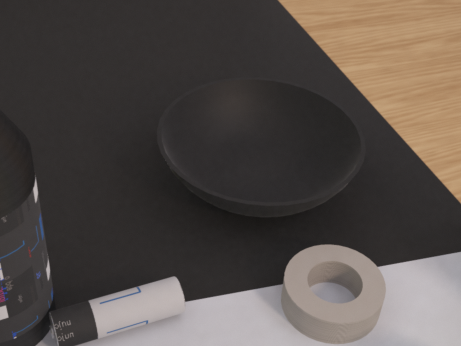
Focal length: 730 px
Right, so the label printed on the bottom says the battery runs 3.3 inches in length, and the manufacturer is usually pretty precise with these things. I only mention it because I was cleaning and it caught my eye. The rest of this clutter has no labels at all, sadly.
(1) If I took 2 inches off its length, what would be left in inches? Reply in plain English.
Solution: Going by the figure you gave, it's 1.3 inches.
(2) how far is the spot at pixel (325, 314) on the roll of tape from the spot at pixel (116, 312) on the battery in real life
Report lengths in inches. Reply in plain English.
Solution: Straight line: 5.2 inches.
